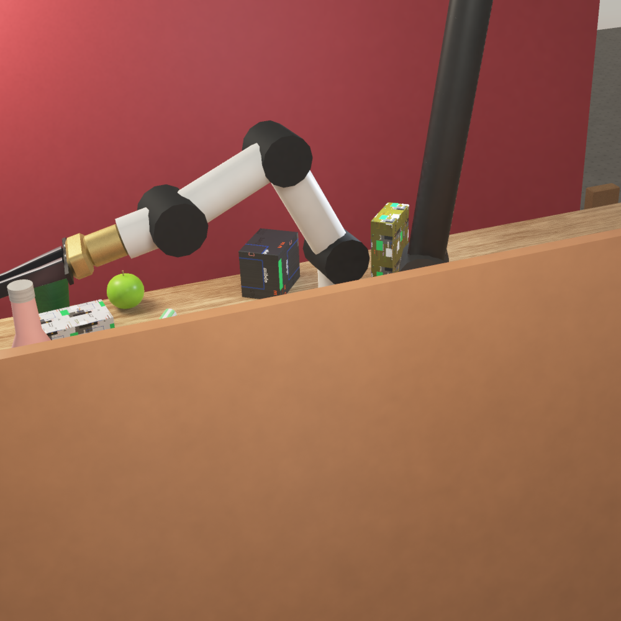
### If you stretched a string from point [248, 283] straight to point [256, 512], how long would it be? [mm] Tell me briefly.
Roughly 620 millimetres in a straight line.

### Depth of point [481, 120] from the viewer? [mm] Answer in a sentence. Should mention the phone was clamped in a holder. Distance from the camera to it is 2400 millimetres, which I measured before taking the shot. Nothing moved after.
It's 2400 millimetres away.

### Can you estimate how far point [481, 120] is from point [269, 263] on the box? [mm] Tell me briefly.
863 millimetres

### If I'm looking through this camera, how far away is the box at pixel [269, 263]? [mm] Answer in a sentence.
The depth is 1793 millimetres.

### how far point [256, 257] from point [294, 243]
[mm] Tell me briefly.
94 millimetres

